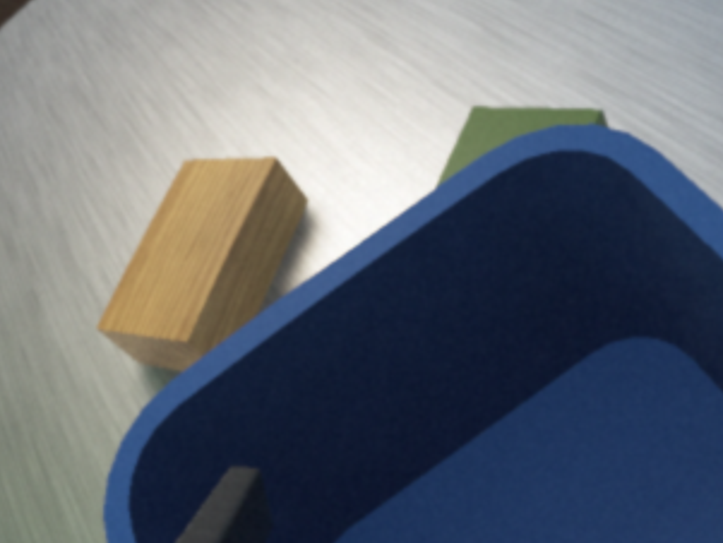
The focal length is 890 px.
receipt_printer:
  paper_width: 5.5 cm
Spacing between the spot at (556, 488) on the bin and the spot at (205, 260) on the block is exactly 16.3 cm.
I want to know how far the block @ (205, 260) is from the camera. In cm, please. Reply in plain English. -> 34.1 cm from the camera.
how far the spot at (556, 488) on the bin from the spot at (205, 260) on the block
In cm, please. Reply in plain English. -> 16.3 cm
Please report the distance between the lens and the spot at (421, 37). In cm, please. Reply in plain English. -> 41 cm from the camera.
